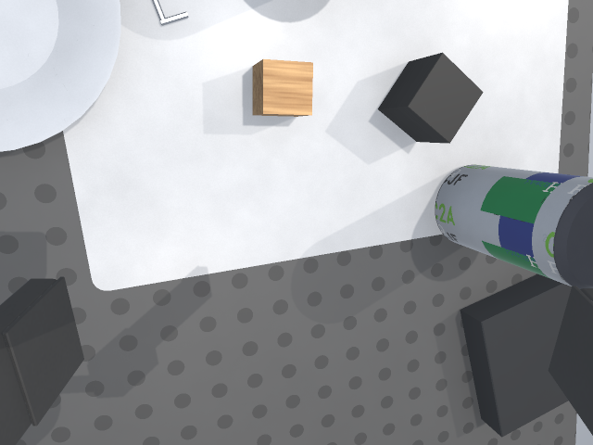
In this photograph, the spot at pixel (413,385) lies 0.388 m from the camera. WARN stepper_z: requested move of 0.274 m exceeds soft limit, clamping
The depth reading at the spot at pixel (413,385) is 0.388 m.
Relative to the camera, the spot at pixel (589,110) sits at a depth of 0.386 m.
